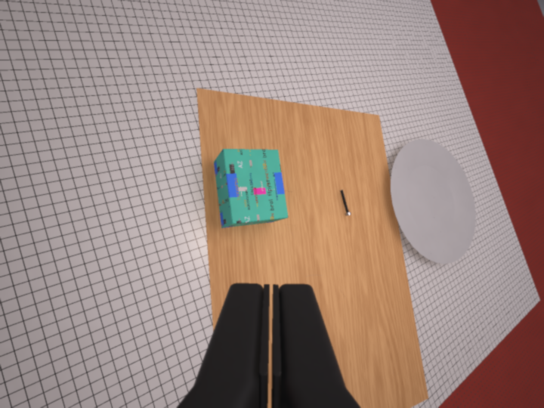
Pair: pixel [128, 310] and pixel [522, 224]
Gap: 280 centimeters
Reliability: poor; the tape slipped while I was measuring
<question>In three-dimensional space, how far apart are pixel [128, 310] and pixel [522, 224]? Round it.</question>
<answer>285 centimeters</answer>
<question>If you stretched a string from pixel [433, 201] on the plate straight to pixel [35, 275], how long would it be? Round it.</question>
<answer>62 centimeters</answer>
